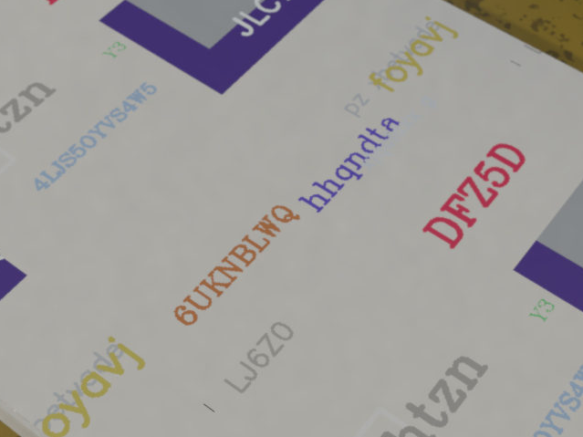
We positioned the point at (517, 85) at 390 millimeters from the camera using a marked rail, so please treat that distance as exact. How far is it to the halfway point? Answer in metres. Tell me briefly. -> It works out to 0.195 m.
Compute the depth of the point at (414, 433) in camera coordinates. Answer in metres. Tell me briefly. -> The depth is 0.31 m.
